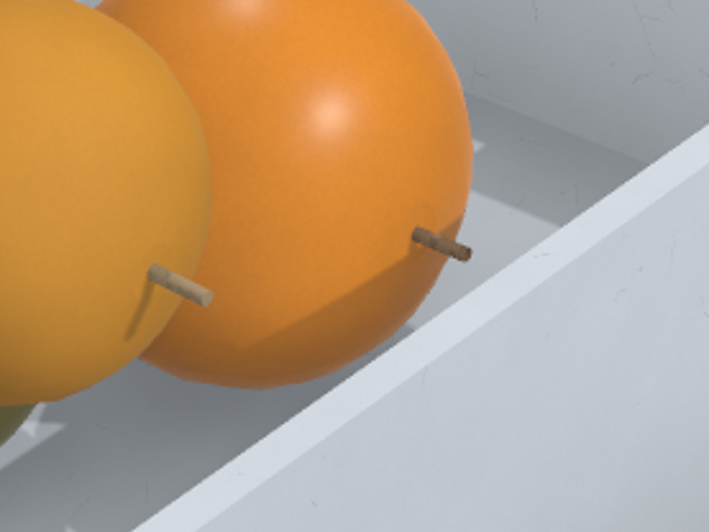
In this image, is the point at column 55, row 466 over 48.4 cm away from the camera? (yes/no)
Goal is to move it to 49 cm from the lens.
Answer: yes
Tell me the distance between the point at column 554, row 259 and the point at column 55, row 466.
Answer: about 11.6 cm
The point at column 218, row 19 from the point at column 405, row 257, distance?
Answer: about 4.9 cm
